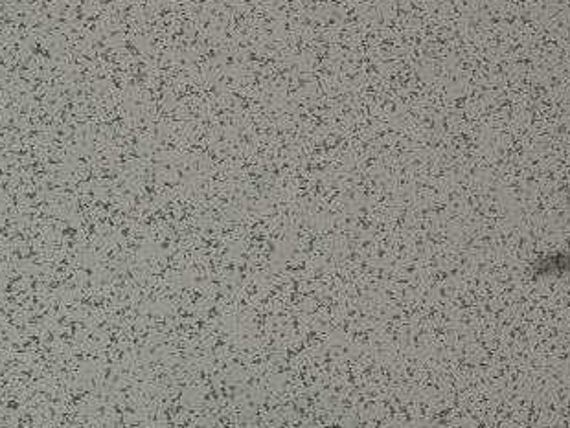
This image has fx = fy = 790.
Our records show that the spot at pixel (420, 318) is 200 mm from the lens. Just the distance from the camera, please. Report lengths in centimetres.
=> 20 cm
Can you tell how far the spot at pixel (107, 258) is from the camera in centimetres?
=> 19.1 cm
